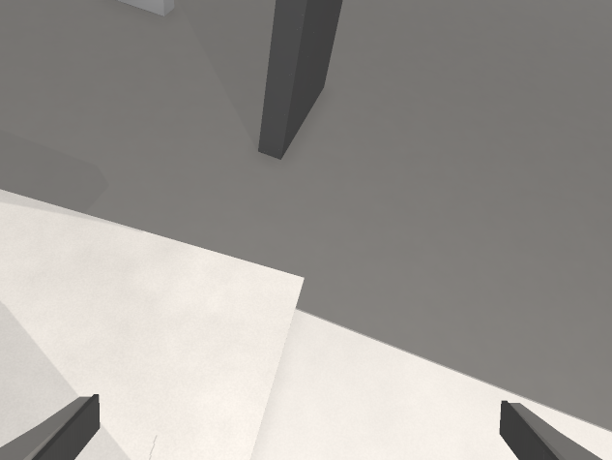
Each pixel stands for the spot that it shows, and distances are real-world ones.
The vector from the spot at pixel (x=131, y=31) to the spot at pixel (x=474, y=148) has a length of 112.8 cm.
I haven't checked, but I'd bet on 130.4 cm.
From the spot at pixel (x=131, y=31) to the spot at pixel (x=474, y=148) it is 112.8 cm.
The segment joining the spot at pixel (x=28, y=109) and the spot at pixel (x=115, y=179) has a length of 34.3 cm.
